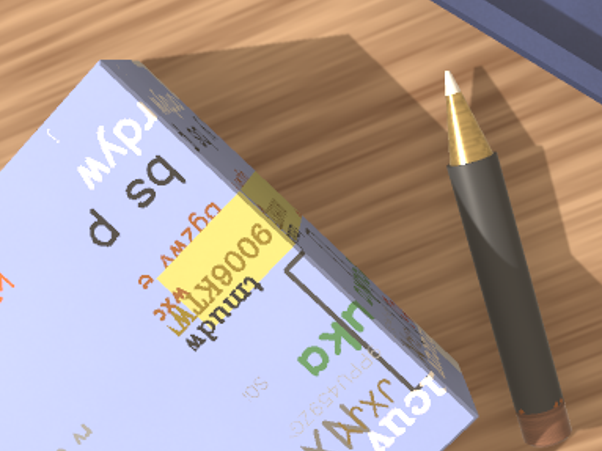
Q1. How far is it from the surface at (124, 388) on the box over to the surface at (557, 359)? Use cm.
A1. around 11.3 centimeters

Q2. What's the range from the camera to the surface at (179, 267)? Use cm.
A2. around 21.2 centimeters

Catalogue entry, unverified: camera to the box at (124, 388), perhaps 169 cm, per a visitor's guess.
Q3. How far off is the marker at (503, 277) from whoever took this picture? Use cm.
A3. around 23.9 centimeters

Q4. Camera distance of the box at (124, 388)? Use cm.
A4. around 21.7 centimeters

